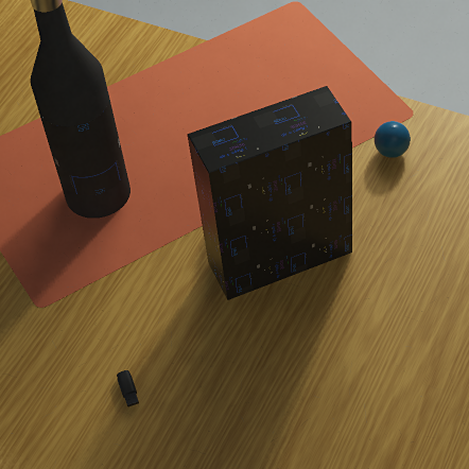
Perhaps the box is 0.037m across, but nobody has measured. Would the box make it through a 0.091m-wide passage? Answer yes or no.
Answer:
no
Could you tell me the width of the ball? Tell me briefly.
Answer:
Roughly 0.041m.
